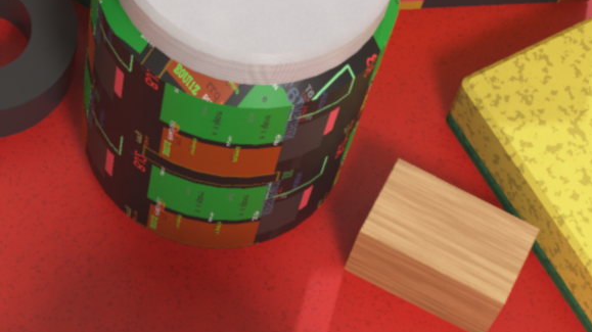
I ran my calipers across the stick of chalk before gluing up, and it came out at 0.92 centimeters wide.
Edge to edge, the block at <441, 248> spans 4.9 centimeters.
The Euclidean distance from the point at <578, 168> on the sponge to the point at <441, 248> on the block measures 5.6 centimeters.
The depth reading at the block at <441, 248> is 57.4 centimeters.
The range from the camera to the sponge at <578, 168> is 59.5 centimeters.
